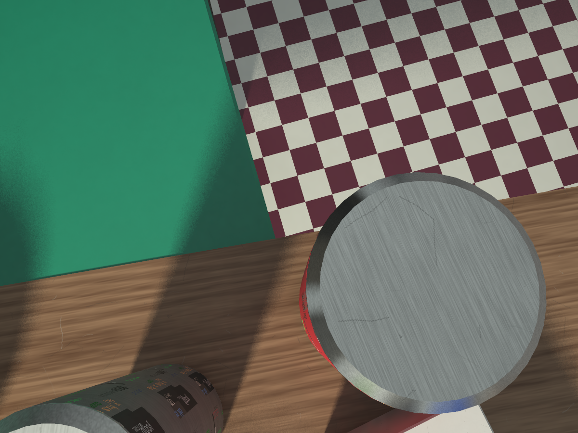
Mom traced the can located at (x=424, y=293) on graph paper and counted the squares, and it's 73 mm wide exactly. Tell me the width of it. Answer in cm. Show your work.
Actual size: about 7.3 cm (from the question)
There's nothing to calculate: the width is 7.3 cm.
